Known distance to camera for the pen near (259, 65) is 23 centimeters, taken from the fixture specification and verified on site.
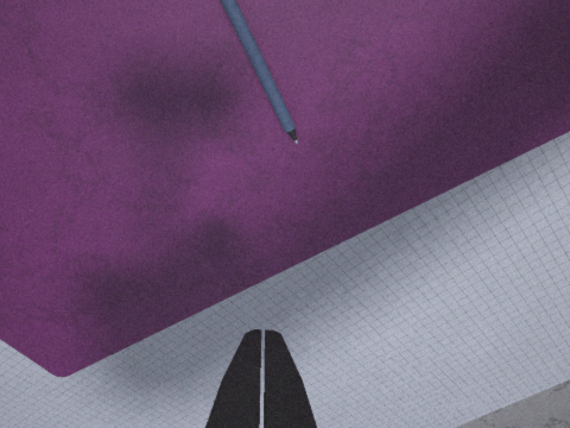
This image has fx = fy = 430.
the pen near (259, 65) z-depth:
23 centimeters
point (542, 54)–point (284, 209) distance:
17.5 centimeters
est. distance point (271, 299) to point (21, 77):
22.2 centimeters
